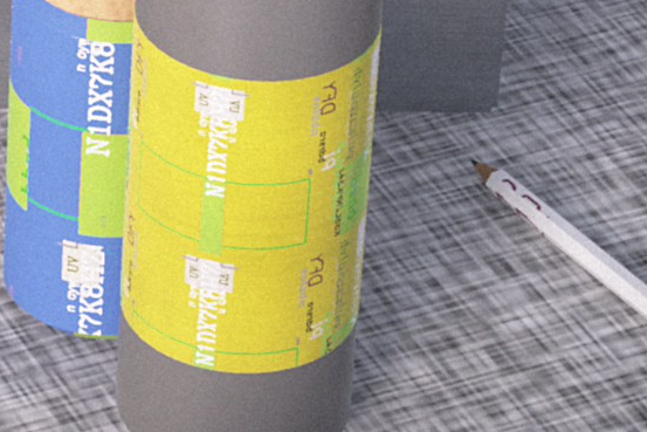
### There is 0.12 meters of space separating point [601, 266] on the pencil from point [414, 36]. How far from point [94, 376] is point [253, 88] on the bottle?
0.16 meters

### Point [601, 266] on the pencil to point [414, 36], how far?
0.12 meters

